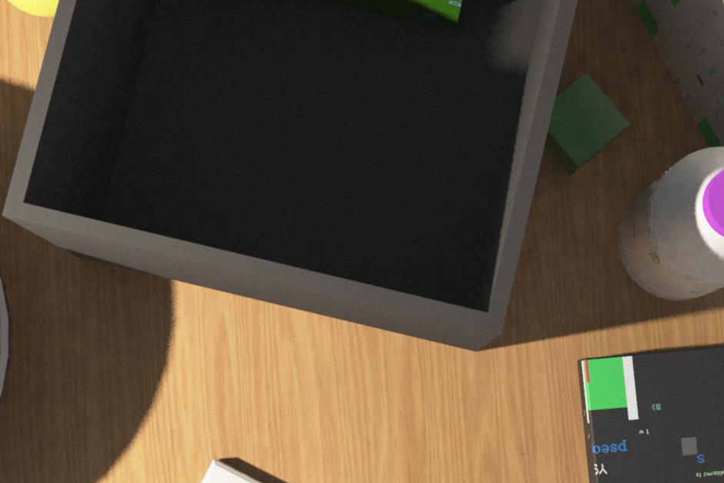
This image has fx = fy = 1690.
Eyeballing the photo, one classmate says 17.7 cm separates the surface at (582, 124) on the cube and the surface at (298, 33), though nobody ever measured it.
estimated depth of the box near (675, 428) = 79.1 cm
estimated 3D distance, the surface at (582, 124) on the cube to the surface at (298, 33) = 14.9 cm
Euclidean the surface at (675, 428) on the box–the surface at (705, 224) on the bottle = 13.5 cm
